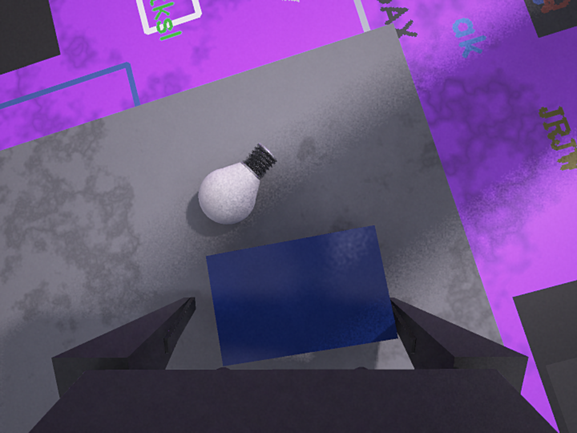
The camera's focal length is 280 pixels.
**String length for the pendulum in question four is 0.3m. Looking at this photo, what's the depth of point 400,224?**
approx. 0.132m

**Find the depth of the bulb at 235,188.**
approx. 0.115m

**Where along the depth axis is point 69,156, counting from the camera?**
approx. 0.147m

